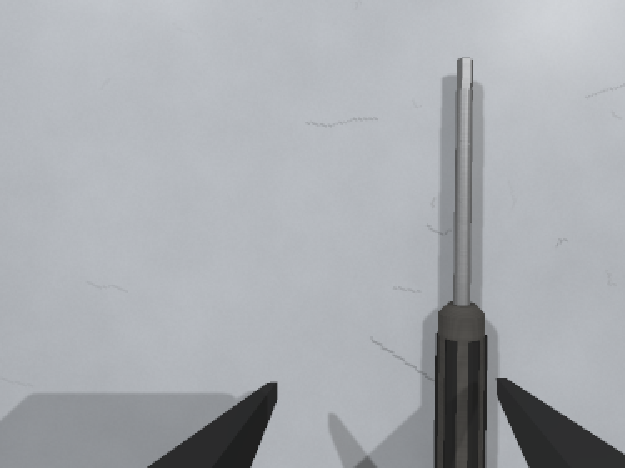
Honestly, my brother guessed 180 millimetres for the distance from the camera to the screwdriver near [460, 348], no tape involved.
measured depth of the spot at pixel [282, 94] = 153 millimetres
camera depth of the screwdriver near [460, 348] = 136 millimetres
